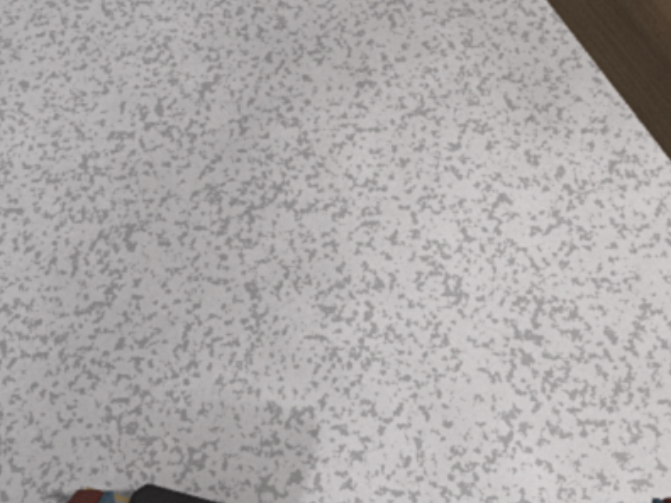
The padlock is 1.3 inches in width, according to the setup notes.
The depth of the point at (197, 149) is 11.3 inches.
